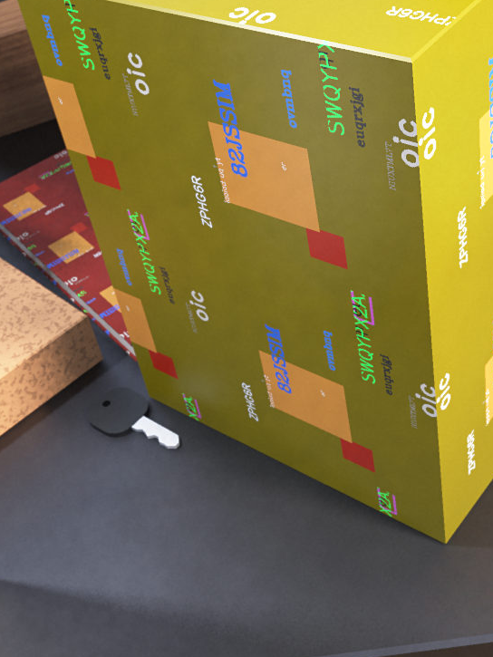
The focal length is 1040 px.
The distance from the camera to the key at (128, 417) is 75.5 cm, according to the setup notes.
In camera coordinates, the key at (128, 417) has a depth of 75.5 cm.
